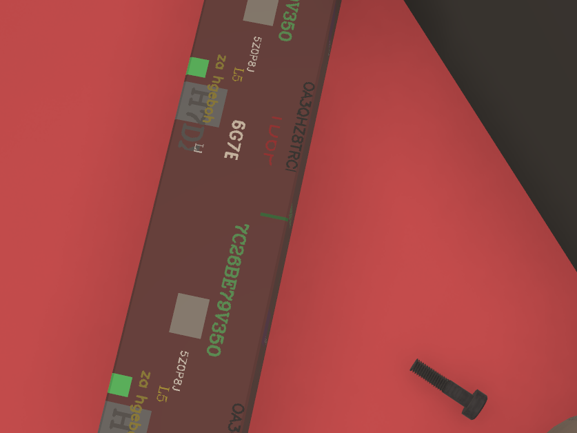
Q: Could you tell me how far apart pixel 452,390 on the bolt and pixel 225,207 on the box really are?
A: ~94 millimeters
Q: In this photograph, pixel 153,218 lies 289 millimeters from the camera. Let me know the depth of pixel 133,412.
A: 277 millimeters from the camera.
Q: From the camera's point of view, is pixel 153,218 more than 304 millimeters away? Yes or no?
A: No
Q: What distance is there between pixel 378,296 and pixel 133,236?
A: It comes to 86 millimeters.
